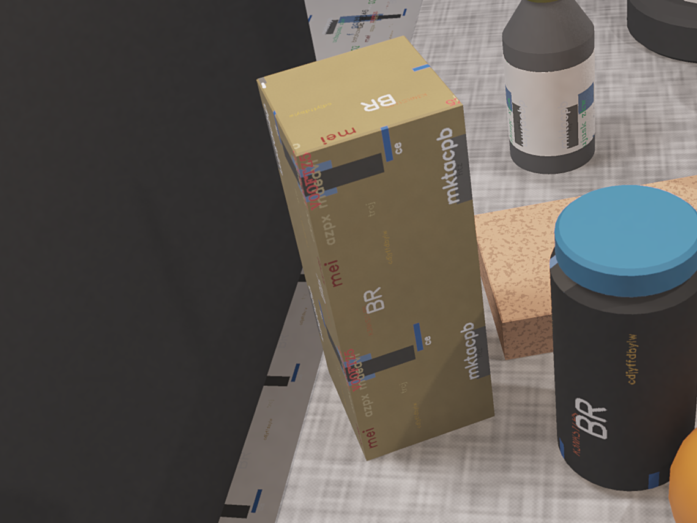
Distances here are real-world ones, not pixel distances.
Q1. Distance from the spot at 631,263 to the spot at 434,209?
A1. 87mm

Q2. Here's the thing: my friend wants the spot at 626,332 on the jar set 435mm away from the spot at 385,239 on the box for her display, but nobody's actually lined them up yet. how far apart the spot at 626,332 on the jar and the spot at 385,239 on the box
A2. 108mm

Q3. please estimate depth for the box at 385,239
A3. 434mm

